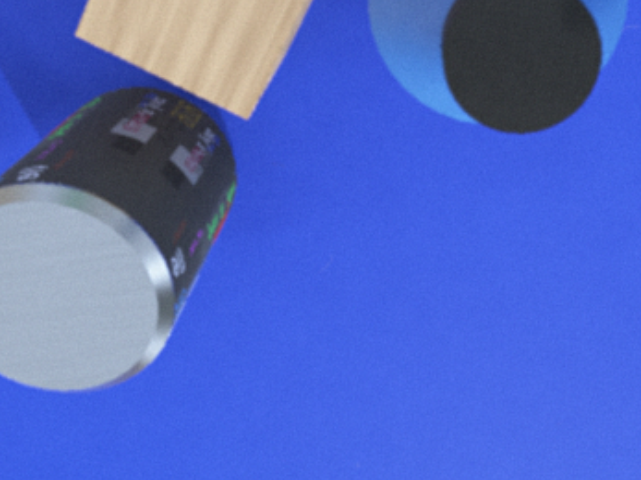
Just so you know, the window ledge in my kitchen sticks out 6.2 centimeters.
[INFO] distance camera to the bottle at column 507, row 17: 15.6 centimeters
